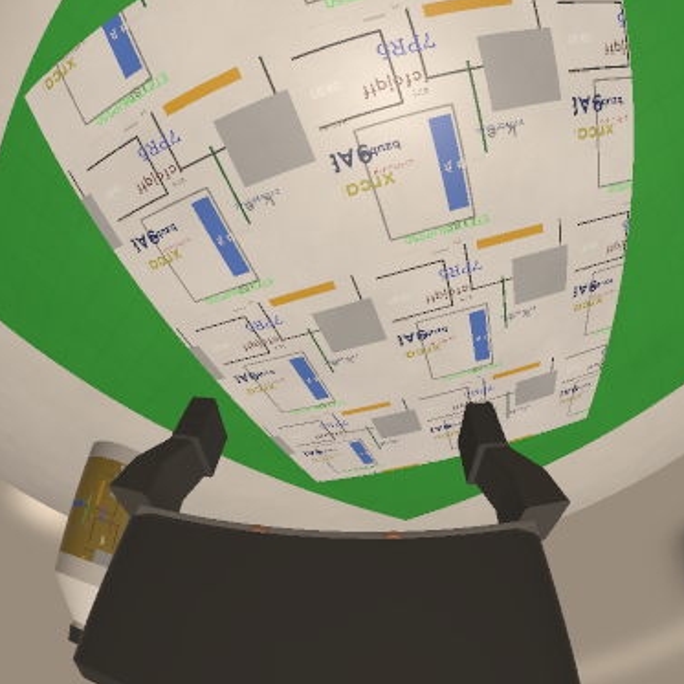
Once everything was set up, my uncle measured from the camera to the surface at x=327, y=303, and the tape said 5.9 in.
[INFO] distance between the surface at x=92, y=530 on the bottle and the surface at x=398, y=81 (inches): 12.1
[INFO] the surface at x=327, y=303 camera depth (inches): 5.9
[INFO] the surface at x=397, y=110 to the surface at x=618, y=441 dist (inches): 13.3
